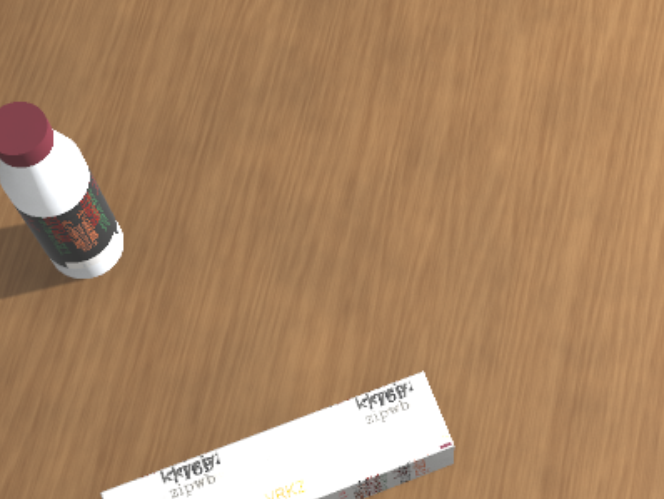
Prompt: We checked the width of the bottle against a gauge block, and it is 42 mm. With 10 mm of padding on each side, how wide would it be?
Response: 62 mm

